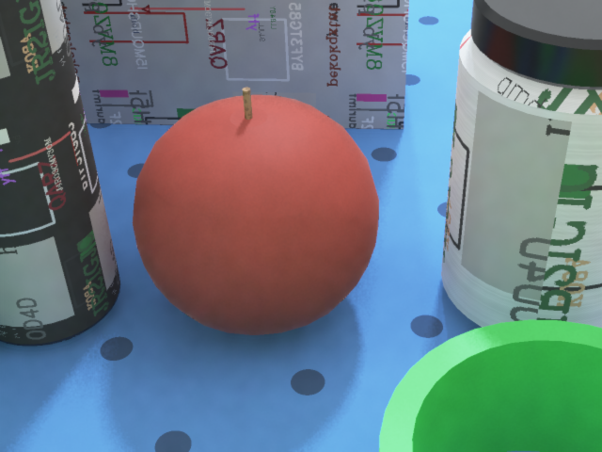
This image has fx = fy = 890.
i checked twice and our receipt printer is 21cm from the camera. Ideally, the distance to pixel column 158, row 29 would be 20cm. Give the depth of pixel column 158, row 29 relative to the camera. about 39.6cm
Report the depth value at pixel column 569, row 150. about 25.1cm
